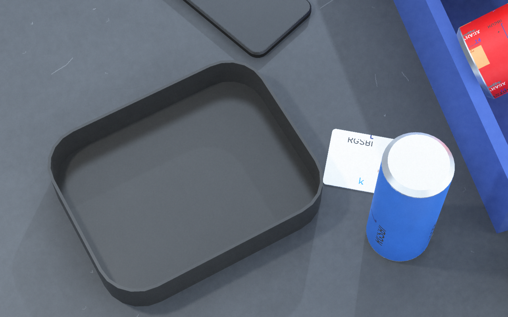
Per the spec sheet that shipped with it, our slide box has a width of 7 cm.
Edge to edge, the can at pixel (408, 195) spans 5 cm.
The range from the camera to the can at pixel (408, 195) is 80 cm.
